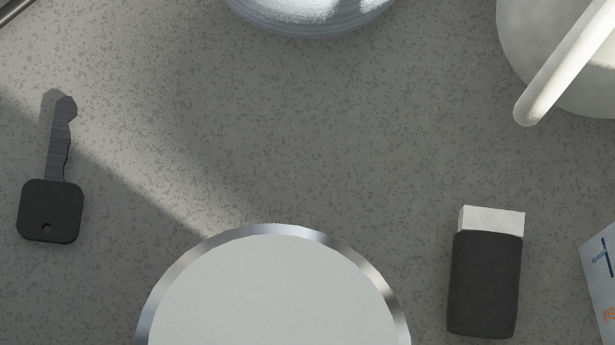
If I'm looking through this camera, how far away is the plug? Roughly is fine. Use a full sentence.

The plug sits 0.38 meters from the camera.

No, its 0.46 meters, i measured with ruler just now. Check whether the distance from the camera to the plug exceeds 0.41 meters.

Yes.

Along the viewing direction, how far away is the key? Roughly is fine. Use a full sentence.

The camera is separated from the key by 0.48 meters.

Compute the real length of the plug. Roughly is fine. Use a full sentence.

Along its longest axis, the plug measures 0.06 meters.

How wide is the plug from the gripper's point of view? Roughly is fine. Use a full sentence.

The width of the plug is 0.03 meters.

